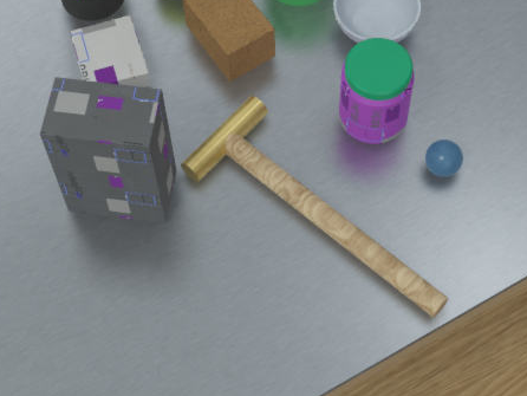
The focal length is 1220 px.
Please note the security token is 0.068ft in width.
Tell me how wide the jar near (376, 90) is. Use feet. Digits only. 0.2
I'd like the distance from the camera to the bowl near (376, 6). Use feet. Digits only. 4.6
